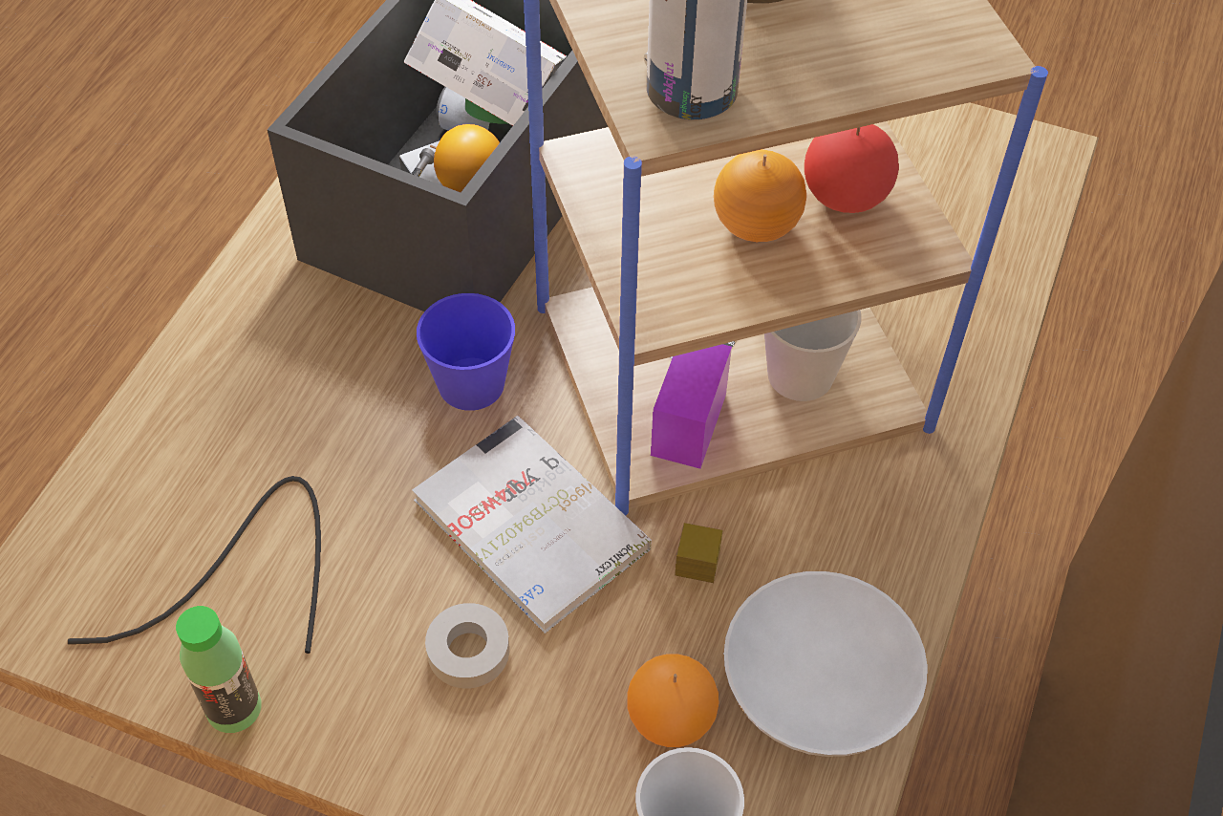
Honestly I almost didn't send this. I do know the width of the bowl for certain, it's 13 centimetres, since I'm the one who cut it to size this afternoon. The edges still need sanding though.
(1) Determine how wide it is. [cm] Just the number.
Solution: 13
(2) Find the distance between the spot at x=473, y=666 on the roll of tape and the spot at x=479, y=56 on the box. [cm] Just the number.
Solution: 46.1
